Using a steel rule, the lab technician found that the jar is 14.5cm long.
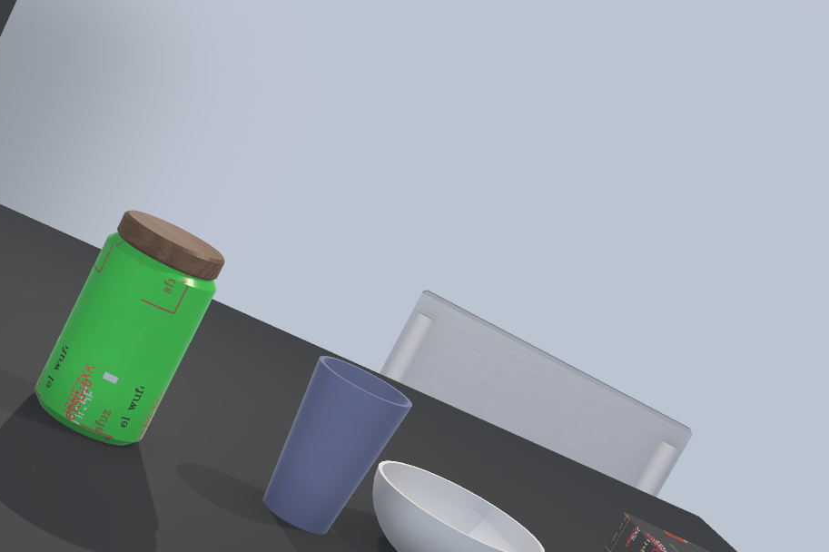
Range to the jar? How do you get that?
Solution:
Physical size ≈ 14.5 cm (your figure)
Edge pixels: (77, 431), (179, 228)
Size in the image = √((179 - 77)² + (431 - 228)²) = 227 px
Focal length ≈ 1730 px
Distance from the camera = focal length × physical size / size in the image = 1730 × 14.5 / 227 = 110.5 cm
